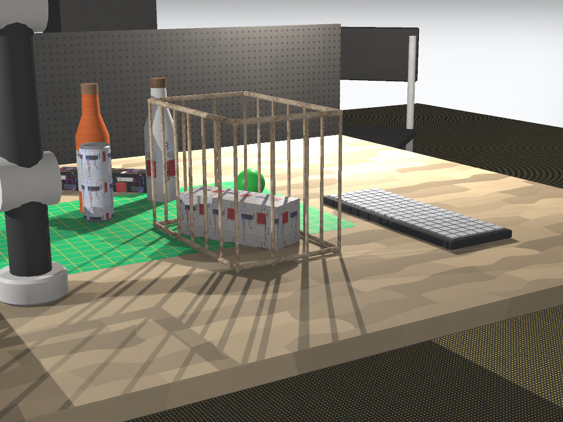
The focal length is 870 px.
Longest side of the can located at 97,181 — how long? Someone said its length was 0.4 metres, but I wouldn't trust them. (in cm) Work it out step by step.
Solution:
Distance from the camera: about 150.2 cm
Edges: (94, 141), (98, 222)
Size in the image = sqrt((98 - 94)^2 + (222 - 141)^2) = 81 px
Physical size = distance from the camera * size in the image / focal length = 150.2 * 81 / 870 = 14.0 cm
